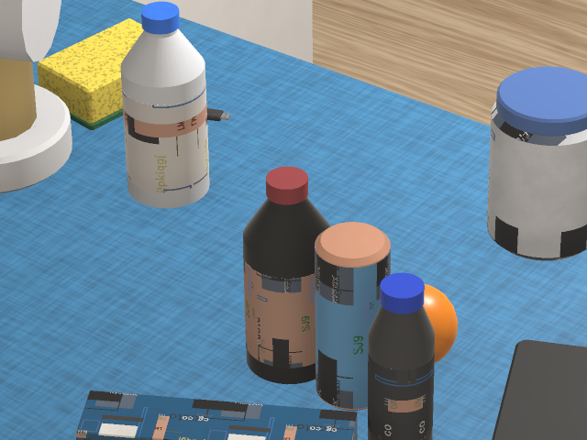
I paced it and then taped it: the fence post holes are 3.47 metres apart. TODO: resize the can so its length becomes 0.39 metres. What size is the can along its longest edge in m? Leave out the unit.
0.14
